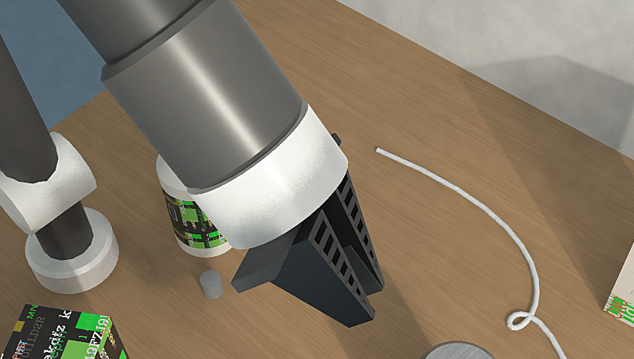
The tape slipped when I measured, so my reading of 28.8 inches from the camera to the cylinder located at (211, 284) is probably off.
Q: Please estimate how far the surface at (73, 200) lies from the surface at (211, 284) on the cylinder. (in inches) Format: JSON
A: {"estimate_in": 5.7}
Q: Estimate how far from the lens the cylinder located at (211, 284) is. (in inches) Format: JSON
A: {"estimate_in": 30.1}
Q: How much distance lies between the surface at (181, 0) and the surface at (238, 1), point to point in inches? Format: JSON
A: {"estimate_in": 29.5}
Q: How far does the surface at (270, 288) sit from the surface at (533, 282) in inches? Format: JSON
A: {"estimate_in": 9.5}
